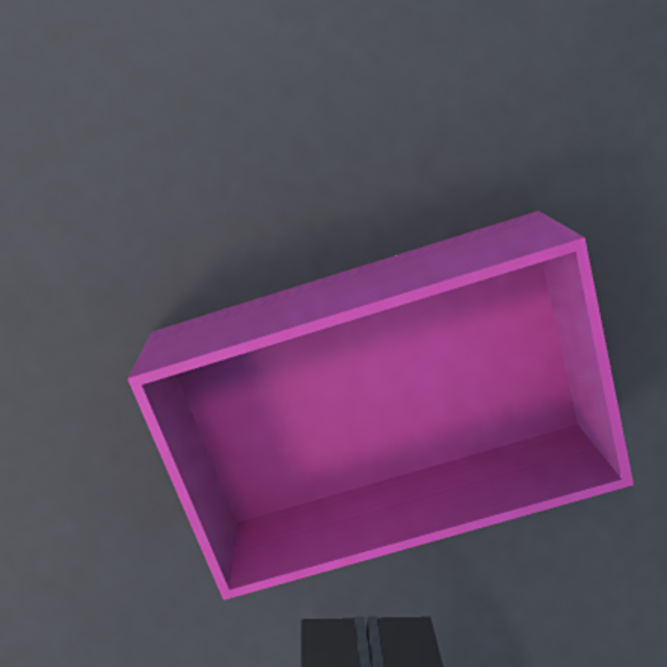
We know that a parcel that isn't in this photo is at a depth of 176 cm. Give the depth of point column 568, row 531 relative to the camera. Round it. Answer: Roughly 30 cm from the viewpoint.
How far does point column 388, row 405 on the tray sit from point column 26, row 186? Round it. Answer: That's roughly 15 cm.
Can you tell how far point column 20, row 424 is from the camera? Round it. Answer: It's 27 cm away.
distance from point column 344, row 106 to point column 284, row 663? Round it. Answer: roughly 23 cm
